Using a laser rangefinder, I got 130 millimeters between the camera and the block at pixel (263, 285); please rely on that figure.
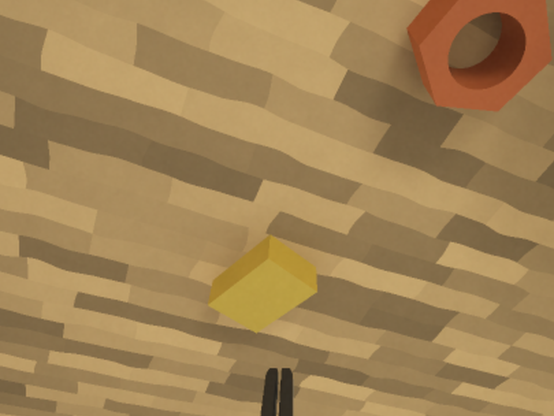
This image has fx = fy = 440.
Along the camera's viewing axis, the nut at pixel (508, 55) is 89 millimeters out.
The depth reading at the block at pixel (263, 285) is 130 millimeters.
